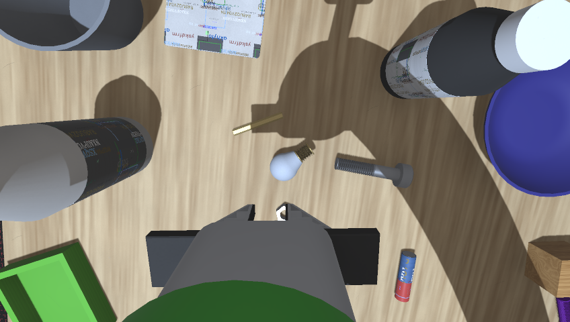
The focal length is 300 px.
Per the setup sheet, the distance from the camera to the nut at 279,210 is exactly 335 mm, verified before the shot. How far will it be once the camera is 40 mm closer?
295 mm
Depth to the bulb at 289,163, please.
307 mm
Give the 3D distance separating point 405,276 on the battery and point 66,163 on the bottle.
345 mm
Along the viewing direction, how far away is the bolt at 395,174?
320 mm
